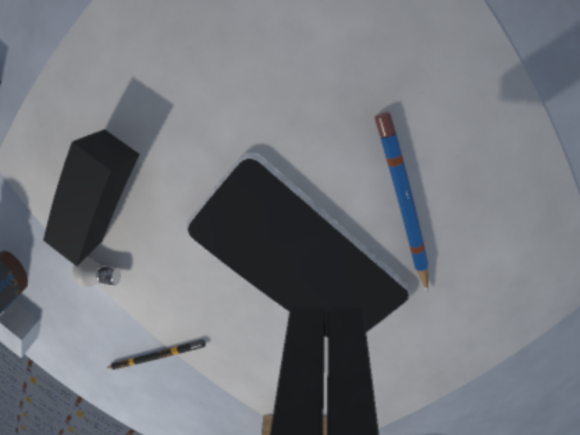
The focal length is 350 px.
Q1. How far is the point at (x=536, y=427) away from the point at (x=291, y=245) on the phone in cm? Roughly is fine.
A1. 42

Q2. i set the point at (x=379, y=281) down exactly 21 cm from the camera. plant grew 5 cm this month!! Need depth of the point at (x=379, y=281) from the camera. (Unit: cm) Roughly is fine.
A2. 21

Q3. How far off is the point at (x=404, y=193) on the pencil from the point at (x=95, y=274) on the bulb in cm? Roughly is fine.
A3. 20

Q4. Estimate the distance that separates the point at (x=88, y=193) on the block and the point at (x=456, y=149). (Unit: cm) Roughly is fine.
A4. 21

